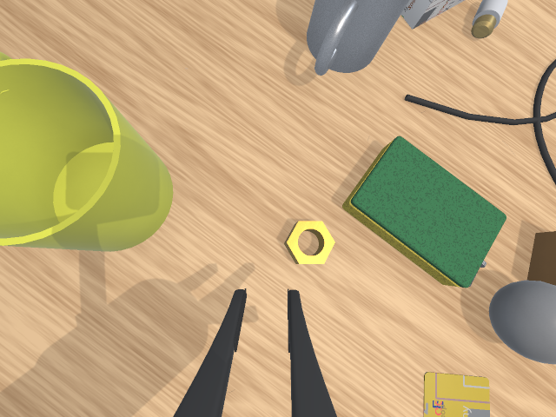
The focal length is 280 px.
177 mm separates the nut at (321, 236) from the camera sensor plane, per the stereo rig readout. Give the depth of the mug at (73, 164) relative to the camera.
175 mm
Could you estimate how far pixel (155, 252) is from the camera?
174 mm
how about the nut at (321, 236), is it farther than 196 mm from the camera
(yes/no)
No
